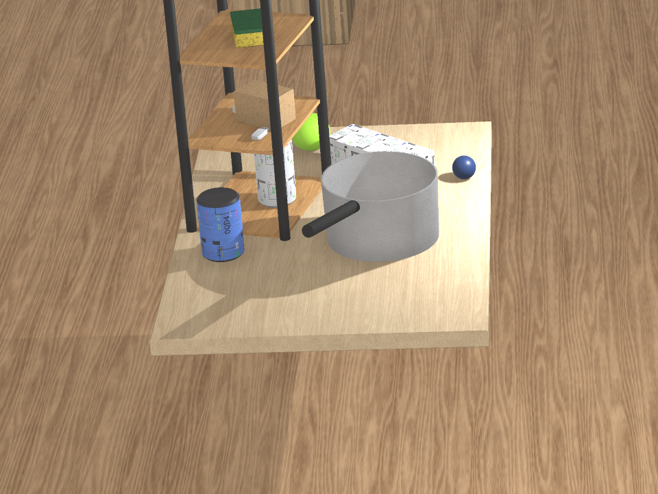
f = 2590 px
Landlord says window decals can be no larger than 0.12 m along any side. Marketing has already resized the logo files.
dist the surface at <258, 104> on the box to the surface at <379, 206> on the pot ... 0.31 m
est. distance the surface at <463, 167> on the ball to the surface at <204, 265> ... 0.53 m
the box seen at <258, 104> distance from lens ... 4.49 m
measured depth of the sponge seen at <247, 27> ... 4.42 m
